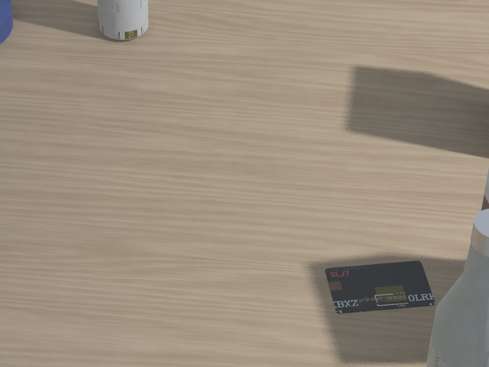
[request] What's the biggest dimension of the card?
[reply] Estimated 0.09 metres.
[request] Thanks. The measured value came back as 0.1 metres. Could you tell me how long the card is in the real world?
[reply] Using the given value, 0.1 metres.
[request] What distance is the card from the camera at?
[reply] 1.4 metres.
